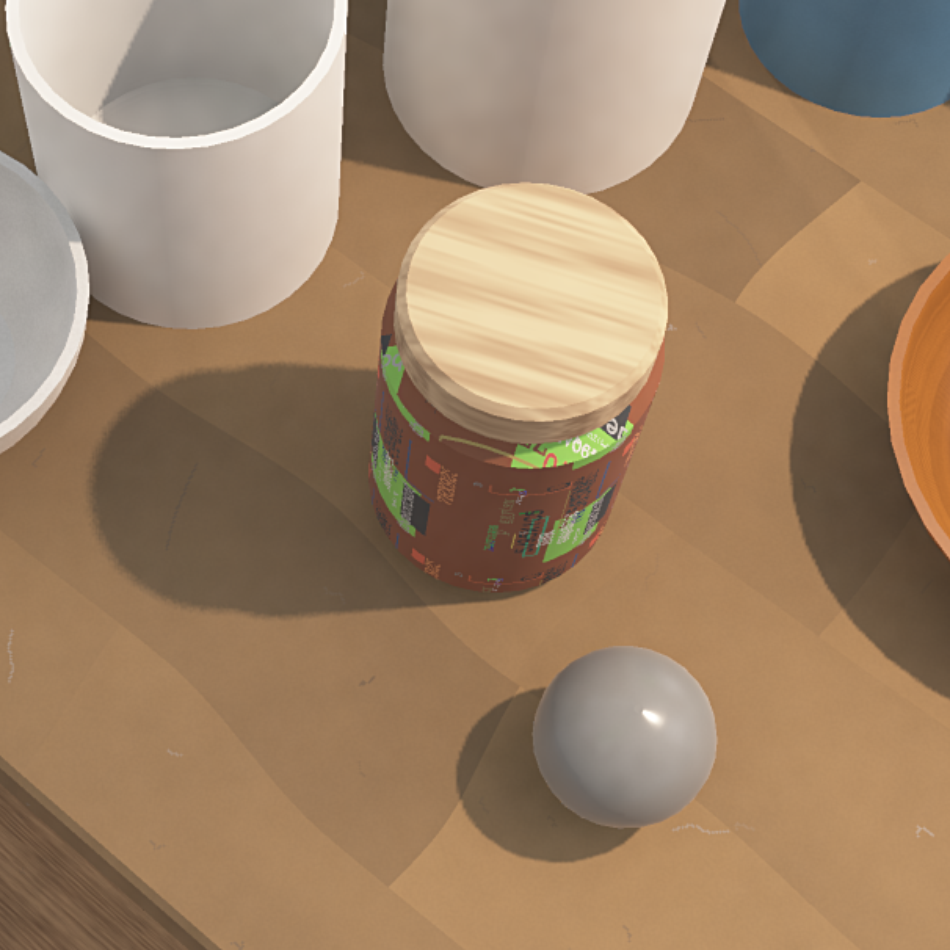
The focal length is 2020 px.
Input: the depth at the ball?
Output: ~0.453 meters.
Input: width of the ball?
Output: ~0.041 meters.
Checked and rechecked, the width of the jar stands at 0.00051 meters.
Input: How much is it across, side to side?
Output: That 0.00051 meters doesn't fit this picture. I'd estimate 0.06 meters.
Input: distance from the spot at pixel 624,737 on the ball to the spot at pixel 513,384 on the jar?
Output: ~0.088 meters.
